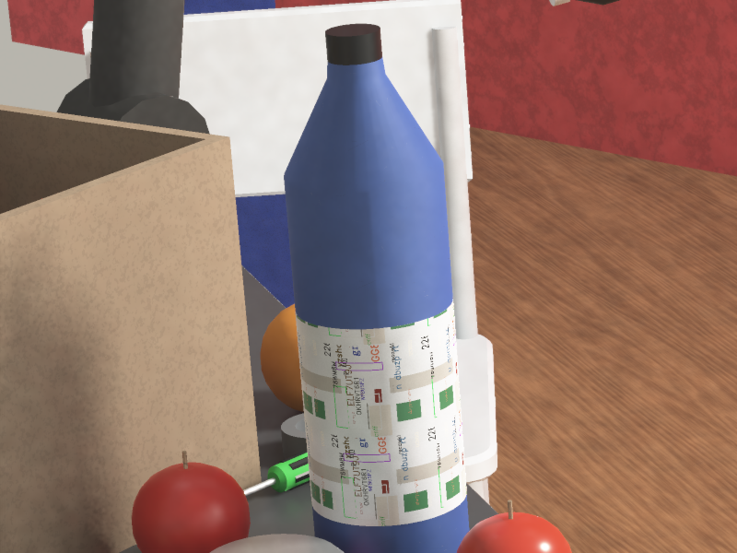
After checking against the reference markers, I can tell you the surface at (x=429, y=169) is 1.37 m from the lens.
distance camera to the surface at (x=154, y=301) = 1.48 m
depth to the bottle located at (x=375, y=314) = 1.37 m
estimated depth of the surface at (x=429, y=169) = 1.37 m
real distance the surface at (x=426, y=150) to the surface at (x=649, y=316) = 2.74 m
